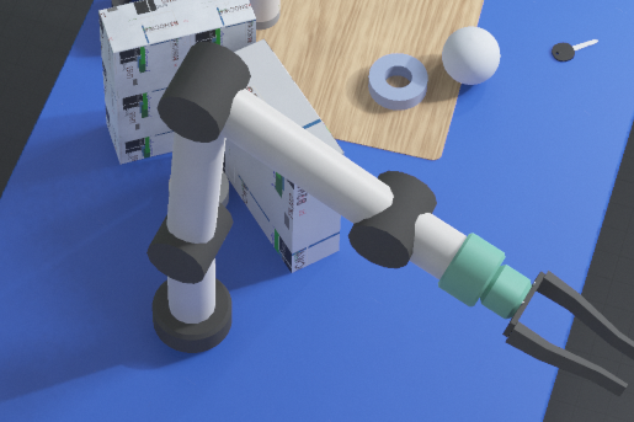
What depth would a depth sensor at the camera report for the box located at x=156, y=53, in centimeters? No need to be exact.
Around 278 centimeters.
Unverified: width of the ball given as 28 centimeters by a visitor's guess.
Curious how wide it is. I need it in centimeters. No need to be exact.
Around 6 centimeters.
